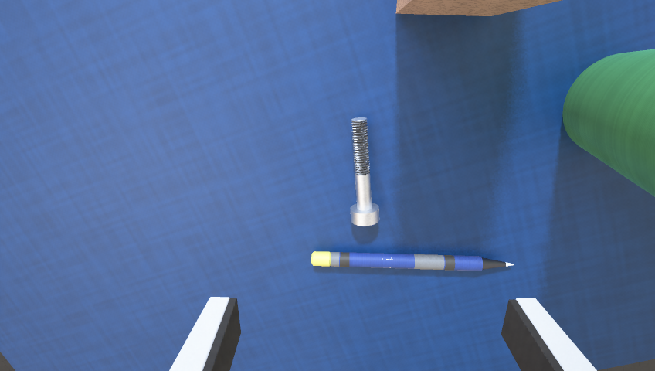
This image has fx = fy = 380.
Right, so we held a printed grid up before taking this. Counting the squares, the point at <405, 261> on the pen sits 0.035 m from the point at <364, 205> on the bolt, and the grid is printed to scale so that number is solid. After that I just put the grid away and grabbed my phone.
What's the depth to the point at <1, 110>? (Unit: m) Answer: 0.17
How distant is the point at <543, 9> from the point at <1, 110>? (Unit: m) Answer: 0.23
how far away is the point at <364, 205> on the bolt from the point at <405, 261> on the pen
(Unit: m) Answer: 0.035
